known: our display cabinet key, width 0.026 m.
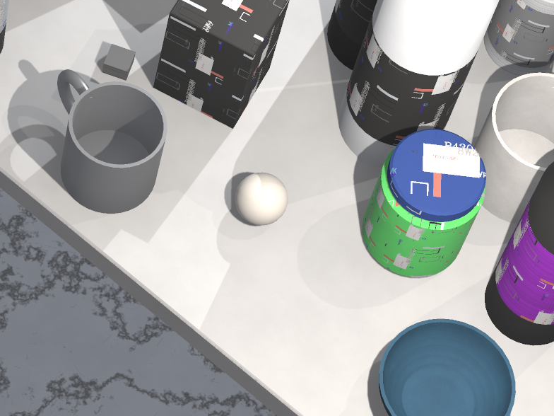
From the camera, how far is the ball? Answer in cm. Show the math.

True size ≈ 4.1 cm
Edge pixels: (242, 180), (279, 217)
Apparent size = sqrt((279 - 242)^2 + (217 - 180)^2) = 52 px
Focal length ≈ 2590 px
Depth = focal length * true size / apparent size = 2590 * 4.1 / 52 = 204.2 cm
